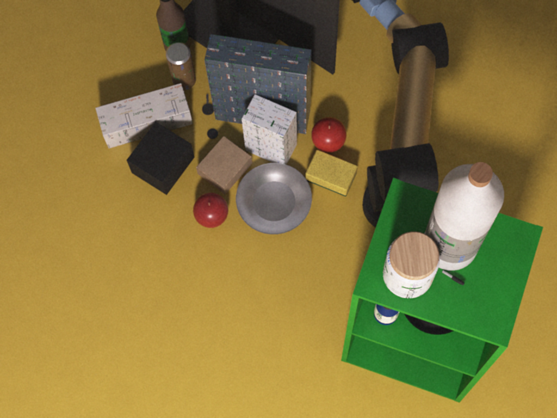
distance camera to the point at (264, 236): 2.26 meters
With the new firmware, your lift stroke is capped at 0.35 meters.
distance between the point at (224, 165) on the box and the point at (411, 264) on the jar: 0.79 meters
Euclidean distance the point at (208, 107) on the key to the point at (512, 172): 0.68 meters
